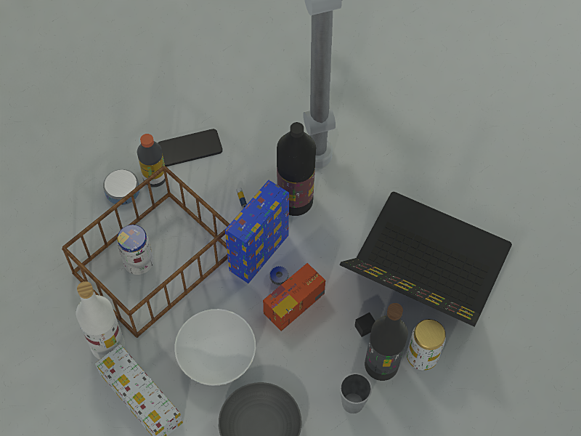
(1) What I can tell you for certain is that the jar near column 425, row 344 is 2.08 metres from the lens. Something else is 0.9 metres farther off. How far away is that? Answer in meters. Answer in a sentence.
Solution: That comes to 2.98 metres.
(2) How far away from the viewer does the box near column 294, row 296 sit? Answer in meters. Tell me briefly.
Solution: Depth: 2.19 metres.
